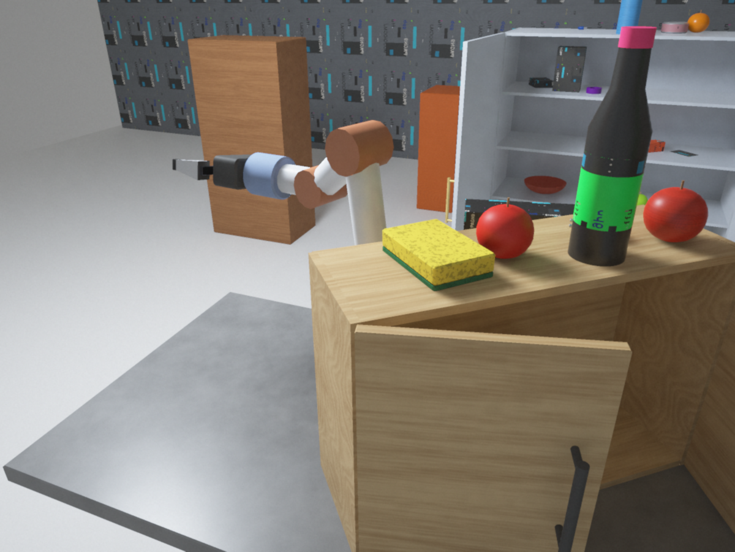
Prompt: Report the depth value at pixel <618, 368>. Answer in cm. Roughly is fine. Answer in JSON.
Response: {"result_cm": 47}

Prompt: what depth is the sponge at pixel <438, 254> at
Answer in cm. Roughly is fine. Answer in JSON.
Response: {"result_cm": 57}

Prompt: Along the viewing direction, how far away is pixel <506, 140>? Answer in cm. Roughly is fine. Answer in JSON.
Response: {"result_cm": 239}

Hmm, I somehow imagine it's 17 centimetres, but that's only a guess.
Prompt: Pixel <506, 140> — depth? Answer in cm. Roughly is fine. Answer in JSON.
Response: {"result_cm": 239}

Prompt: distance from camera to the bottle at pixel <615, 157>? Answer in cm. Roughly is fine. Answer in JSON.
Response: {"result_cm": 56}

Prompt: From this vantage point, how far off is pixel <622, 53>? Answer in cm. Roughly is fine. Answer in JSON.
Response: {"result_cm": 53}

